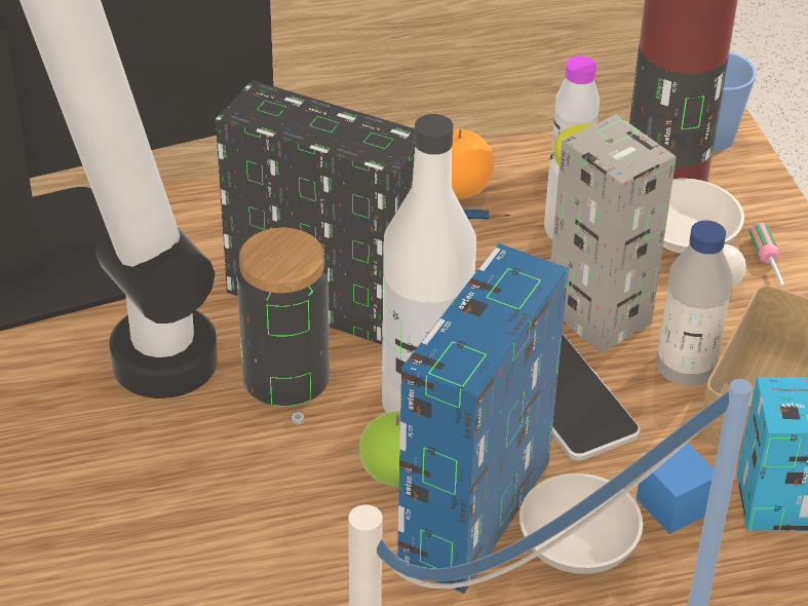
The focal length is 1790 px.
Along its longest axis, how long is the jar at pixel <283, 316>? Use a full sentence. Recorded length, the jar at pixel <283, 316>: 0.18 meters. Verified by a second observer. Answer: The span of the jar at pixel <283, 316> along its longest direction is 0.18 meters.
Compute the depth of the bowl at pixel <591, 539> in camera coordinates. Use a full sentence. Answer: Seen from the camera, the bowl at pixel <591, 539> lies at a depth of 1.66 meters.
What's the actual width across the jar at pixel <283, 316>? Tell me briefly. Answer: For the jar at pixel <283, 316>, the width is 0.08 meters.
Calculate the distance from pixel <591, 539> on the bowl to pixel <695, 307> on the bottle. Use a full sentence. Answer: A straight line from pixel <591, 539> on the bowl to pixel <695, 307> on the bottle would be 0.26 meters long.
